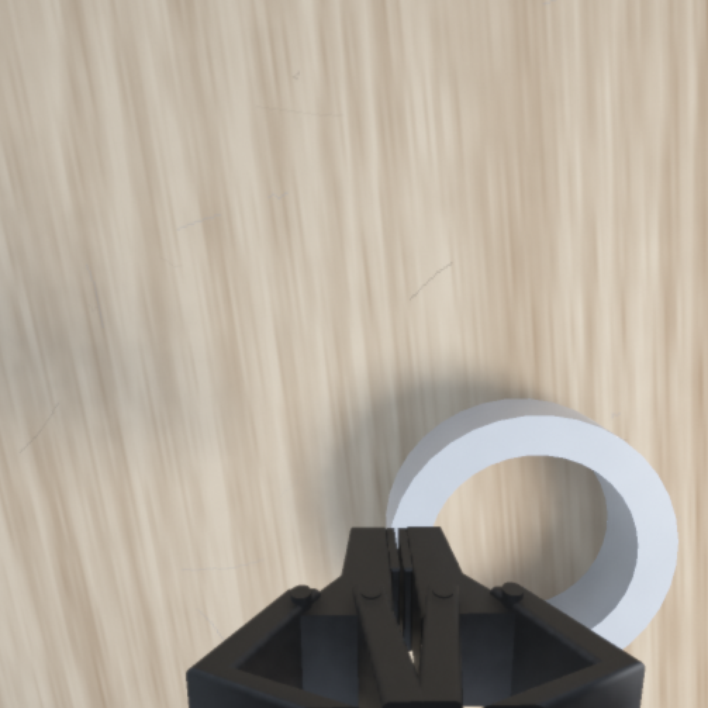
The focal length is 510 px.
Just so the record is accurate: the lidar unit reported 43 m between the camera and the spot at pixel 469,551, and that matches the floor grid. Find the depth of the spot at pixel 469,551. About 0.21 m, going by the photo. Is 43 m a typo?
